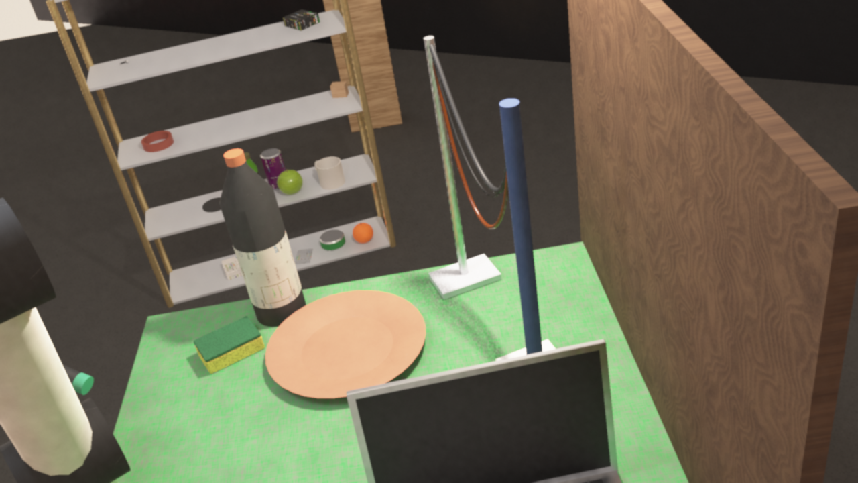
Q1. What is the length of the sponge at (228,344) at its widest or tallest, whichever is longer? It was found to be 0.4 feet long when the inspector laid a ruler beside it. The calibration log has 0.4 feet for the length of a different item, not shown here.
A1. 0.4 feet

